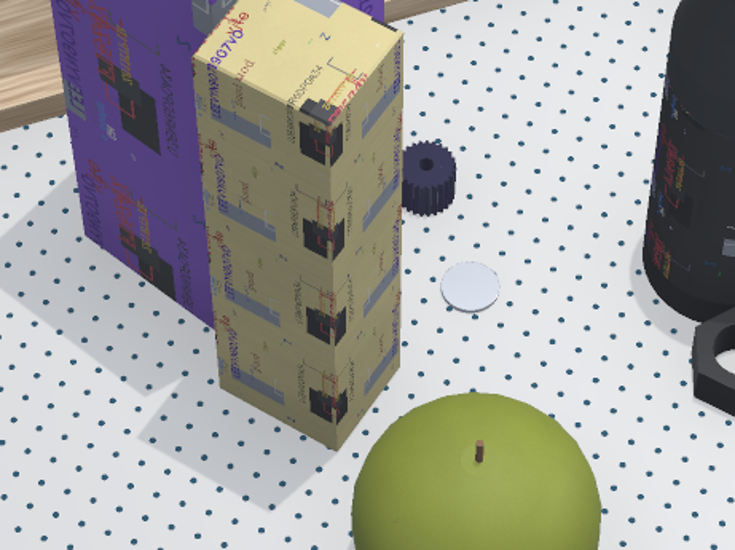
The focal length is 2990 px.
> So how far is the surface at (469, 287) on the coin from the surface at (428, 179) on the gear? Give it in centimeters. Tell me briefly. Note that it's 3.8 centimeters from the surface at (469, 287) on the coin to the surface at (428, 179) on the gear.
The answer is 3.8 cm.
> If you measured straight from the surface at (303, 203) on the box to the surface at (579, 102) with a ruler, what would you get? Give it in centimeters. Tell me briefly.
Straight line: 20.5 cm.
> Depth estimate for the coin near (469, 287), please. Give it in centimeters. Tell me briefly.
The camera is 96.3 cm from the coin near (469, 287).
